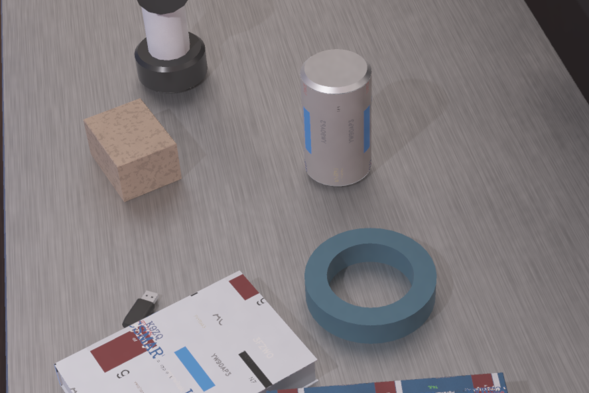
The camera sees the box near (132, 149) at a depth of 109.7 cm.
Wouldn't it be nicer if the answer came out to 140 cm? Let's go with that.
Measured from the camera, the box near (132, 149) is 109.7 cm away.
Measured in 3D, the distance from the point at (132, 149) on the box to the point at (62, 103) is 17.2 cm.
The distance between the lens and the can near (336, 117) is 105.1 cm.
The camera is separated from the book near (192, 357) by 93.3 cm.
